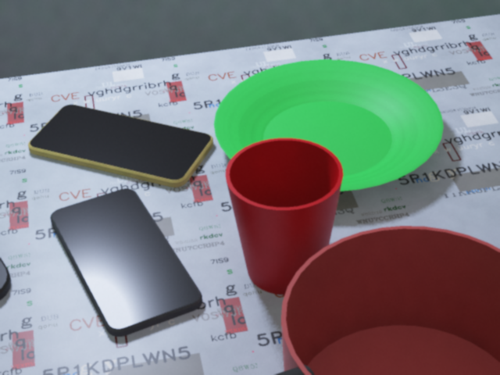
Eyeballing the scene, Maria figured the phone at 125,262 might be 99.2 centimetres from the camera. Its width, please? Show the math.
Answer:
Depth ≈ 81.7 cm
Opposite edges: (82, 282), (165, 239)
Apparent size = √((165 - 82)² + (282 - 239)²) = 93 px
Focal length ≈ 1040 px
Real size = depth × apparent size / focal length = 81.7 × 93 / 1040 = 7.3 cm
